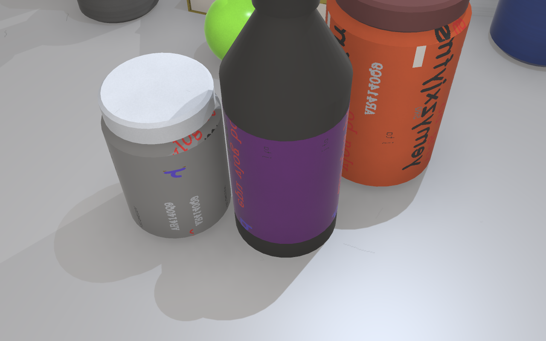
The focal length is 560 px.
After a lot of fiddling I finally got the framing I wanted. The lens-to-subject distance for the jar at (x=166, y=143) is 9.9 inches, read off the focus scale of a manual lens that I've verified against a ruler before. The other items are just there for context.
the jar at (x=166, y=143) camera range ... 9.9 inches
